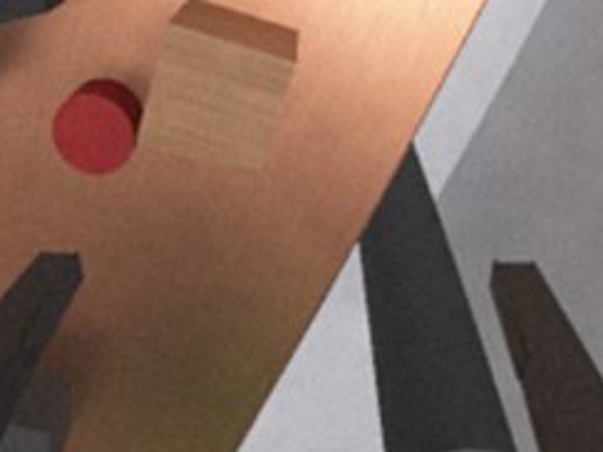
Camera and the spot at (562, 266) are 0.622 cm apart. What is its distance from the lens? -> That 0.622 cm doesn't fit this picture. I'd estimate 0.622 metres.
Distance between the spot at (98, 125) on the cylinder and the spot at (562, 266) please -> 0.505 metres
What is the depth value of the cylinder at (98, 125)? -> 0.265 metres
